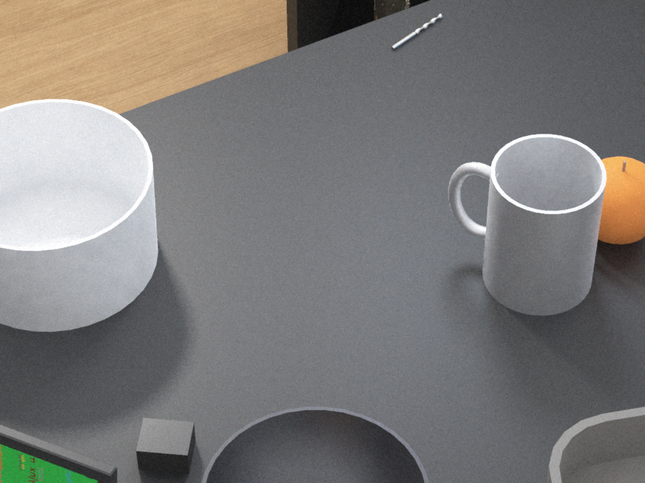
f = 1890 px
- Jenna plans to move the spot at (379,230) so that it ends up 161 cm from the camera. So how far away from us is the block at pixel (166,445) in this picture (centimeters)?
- 137 cm.
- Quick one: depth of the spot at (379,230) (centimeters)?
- 155 cm.
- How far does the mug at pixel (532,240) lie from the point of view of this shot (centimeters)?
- 143 cm.
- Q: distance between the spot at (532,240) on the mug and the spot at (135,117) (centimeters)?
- 41 cm.
